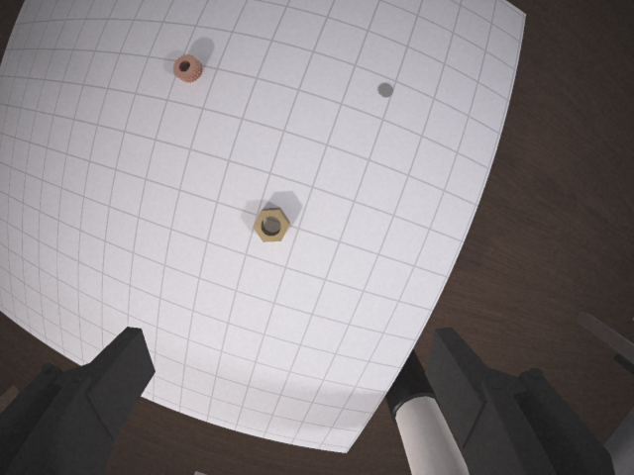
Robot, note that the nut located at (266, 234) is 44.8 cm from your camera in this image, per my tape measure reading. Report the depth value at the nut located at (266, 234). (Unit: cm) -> The range from the camera to the nut located at (266, 234) is 44.8 cm.
